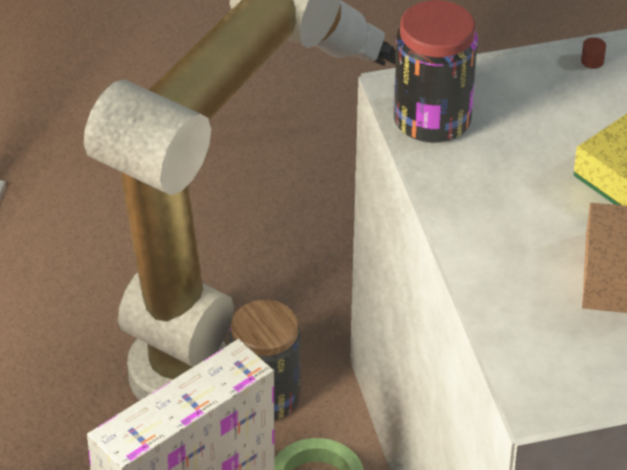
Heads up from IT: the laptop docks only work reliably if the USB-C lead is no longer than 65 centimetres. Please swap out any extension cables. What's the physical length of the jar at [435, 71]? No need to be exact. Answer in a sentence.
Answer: The longest visible dimension of the jar at [435, 71] is 14 centimetres.
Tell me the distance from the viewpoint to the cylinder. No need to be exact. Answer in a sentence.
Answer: Relative to the camera, the cylinder sits at a depth of 231 centimetres.
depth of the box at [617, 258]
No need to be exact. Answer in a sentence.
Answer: In camera coordinates, the box at [617, 258] has a depth of 206 centimetres.
